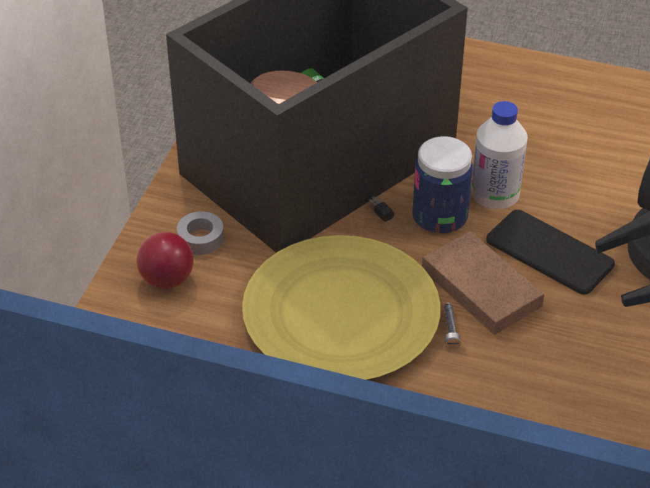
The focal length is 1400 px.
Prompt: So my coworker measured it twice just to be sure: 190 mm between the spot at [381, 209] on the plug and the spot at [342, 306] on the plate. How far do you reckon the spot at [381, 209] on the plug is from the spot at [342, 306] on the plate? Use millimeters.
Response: 190 mm

